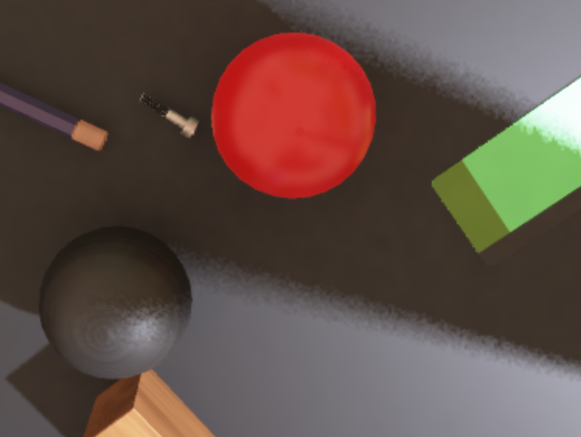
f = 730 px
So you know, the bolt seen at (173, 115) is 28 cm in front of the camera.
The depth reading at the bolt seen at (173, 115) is 28 cm.
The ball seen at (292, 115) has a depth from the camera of 23 cm.
